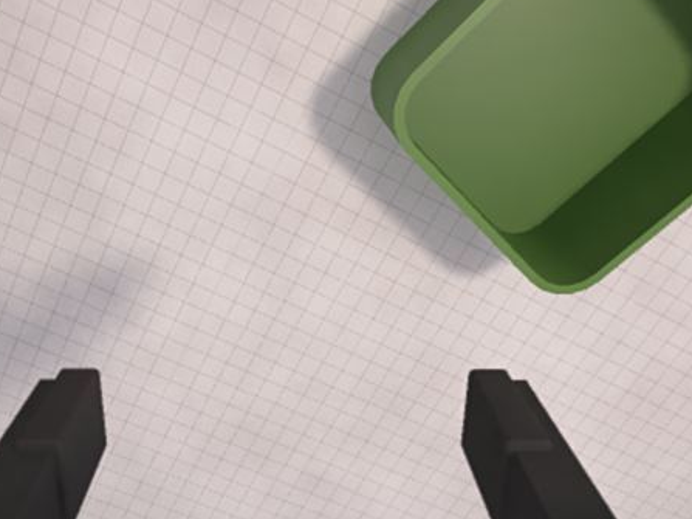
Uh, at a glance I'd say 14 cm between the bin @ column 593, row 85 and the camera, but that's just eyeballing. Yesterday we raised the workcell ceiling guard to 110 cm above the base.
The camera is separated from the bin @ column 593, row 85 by 31 cm.
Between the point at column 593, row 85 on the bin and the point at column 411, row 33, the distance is 8 cm.
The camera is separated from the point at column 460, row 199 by 26 cm.
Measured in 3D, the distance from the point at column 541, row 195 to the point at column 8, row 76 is 23 cm.
